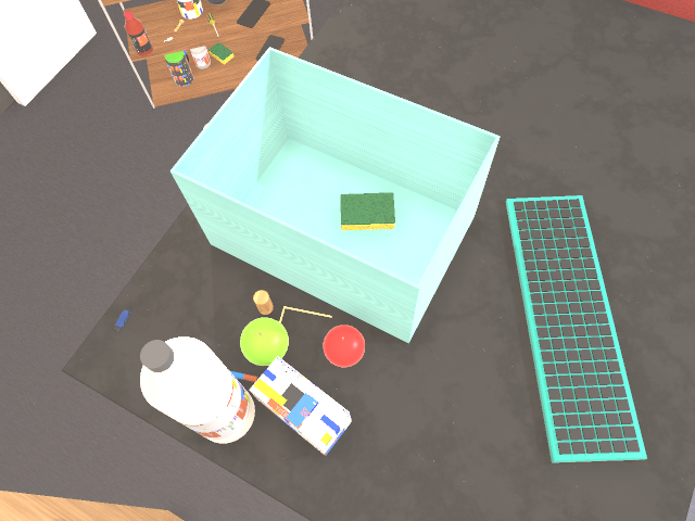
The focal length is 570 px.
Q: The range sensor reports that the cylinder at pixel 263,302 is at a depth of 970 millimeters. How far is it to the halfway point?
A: 485 millimeters
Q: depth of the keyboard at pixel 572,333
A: 959 millimeters
